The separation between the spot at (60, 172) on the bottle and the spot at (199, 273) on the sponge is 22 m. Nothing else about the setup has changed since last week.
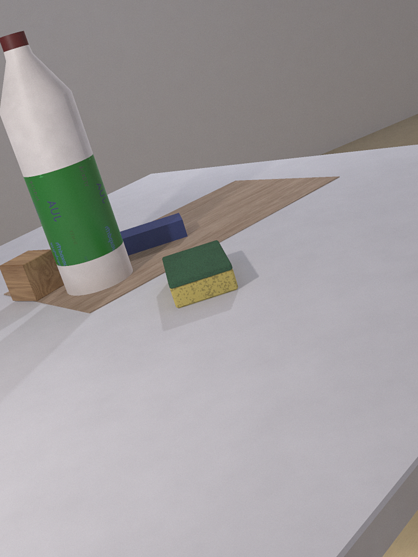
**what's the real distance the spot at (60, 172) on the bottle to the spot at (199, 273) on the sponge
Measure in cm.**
That 22 m doesn't fit this picture. I'd estimate 22 centimetres.

